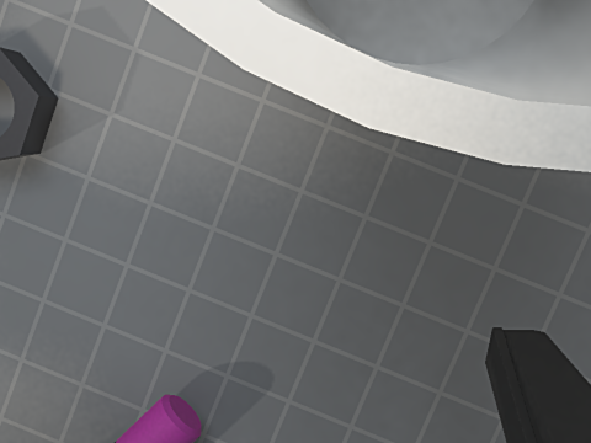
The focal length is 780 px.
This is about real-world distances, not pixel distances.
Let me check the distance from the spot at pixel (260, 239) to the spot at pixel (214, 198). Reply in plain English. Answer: Somewhere around 1.2 centimeters.
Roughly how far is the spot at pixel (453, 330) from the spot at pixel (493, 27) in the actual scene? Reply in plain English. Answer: Around 5.6 centimeters.
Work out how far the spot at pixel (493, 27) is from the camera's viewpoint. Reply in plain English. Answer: Looks like 13.8 centimeters.
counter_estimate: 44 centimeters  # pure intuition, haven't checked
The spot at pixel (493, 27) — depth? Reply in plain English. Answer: 13.8 centimeters from the camera.
